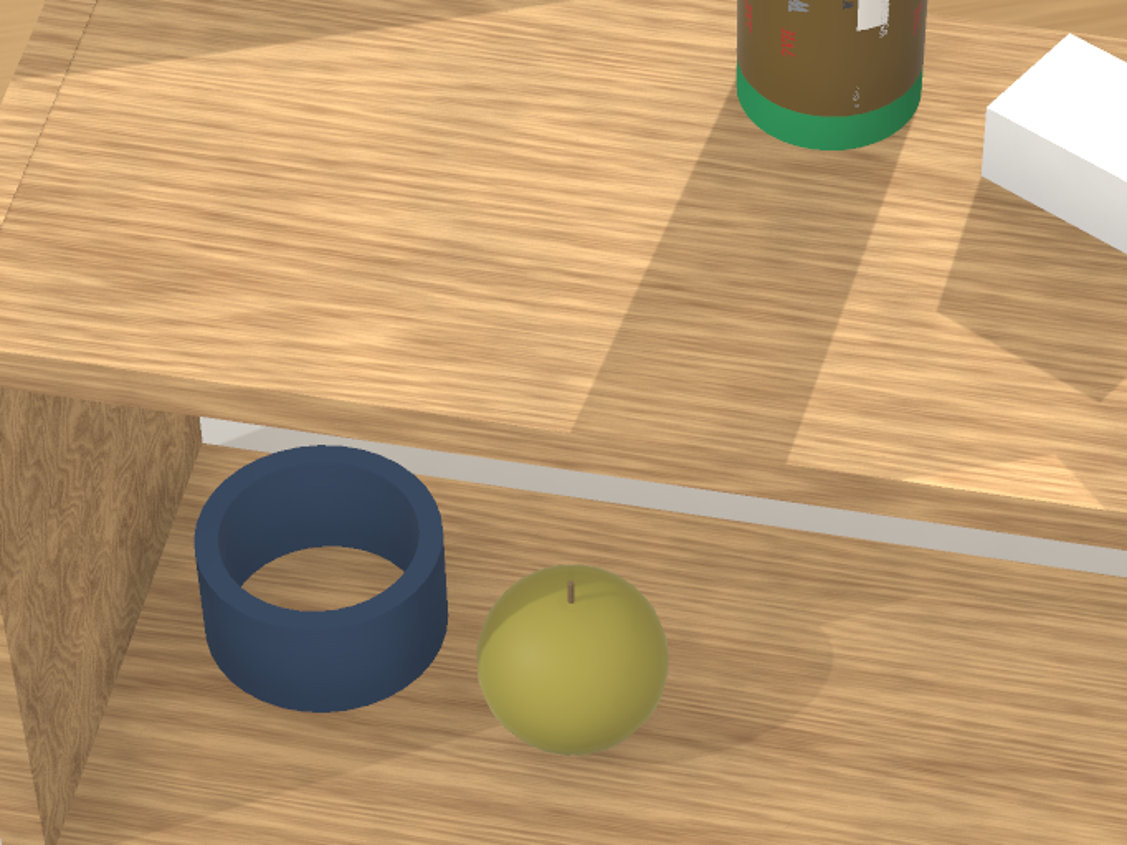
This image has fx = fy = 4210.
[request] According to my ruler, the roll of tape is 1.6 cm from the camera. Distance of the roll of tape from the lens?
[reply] I think there's been a mix-up: it looks like 1.64 meters, not 1.6 cm.
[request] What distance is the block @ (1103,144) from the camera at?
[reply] 1.36 meters
